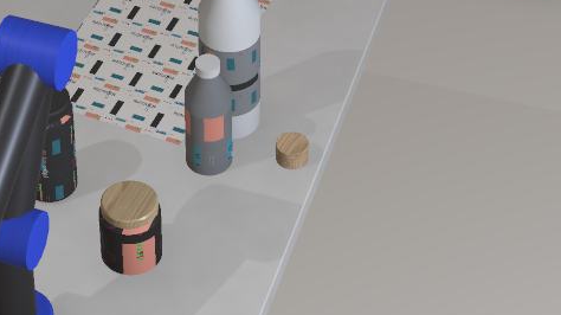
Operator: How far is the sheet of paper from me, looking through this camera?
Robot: 3.5 m
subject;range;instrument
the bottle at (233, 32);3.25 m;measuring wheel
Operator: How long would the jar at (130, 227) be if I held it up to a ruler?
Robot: 0.11 m
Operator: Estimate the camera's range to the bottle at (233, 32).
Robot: 3.25 m
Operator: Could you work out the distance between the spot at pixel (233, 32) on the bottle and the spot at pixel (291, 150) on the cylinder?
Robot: 0.18 m
